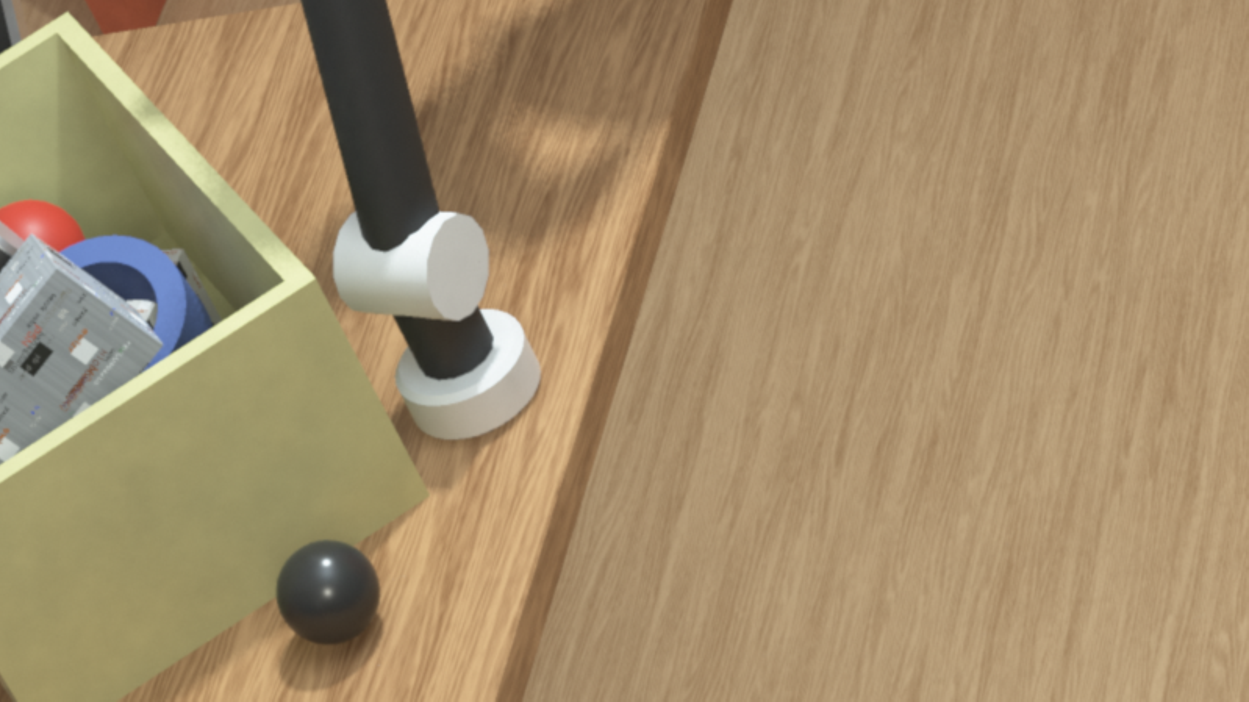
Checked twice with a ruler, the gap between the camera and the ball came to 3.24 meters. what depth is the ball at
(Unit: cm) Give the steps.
Distance from the camera ≈ 324.0 cm (given)
Answer: 324.0 cm
